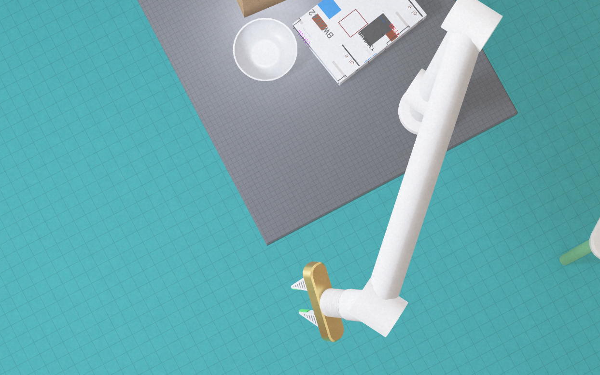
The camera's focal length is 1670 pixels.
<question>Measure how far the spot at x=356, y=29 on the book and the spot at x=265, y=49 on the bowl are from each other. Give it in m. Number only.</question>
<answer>0.19</answer>
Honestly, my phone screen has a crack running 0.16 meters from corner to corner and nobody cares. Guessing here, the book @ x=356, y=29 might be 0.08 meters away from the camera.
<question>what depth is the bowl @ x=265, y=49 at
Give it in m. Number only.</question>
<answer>3.34</answer>
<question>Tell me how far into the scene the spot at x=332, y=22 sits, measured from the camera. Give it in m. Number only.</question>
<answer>3.32</answer>
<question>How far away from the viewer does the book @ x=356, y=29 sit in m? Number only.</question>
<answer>3.32</answer>
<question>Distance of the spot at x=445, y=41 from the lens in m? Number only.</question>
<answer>2.95</answer>
